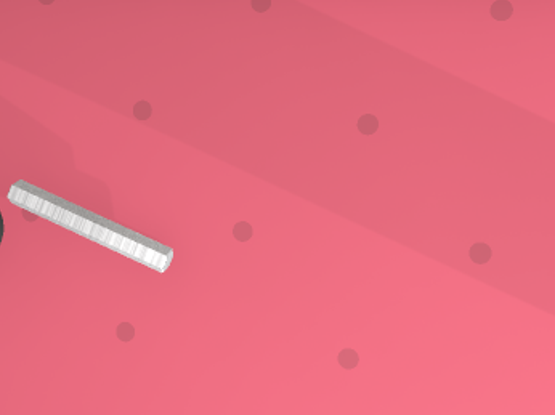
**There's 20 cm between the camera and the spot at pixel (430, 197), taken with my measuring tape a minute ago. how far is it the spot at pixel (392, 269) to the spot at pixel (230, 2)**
approx. 10.7 cm

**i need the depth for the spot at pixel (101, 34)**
approx. 21.5 cm

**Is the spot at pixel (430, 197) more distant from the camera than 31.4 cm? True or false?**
false

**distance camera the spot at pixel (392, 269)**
approx. 20.2 cm

